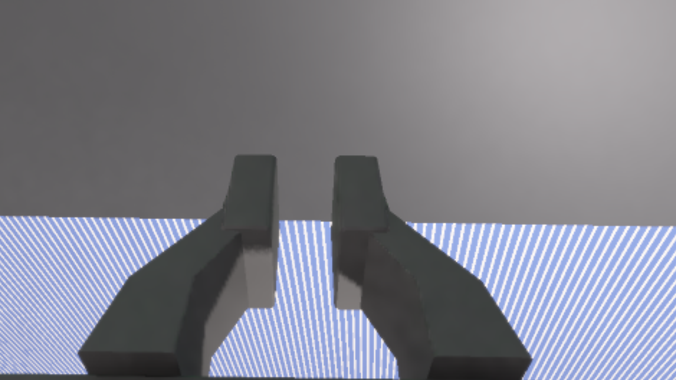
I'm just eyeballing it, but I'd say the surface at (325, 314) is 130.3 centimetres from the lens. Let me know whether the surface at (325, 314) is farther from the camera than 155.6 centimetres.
yes
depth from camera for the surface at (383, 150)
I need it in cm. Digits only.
44.5
